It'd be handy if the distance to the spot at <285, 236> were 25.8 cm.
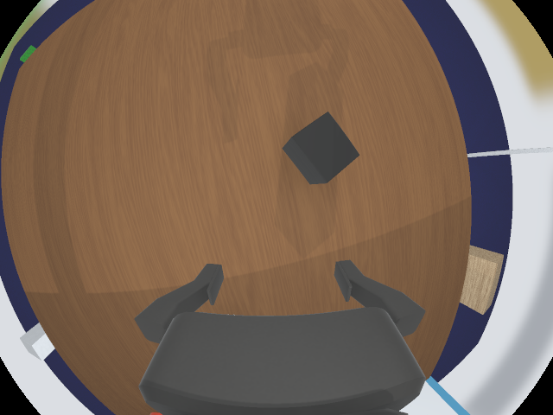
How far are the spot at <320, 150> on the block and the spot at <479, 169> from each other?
261.1 cm
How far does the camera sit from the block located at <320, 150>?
13 cm
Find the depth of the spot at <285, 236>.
17.5 cm
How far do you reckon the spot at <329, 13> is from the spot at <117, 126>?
28.6 cm
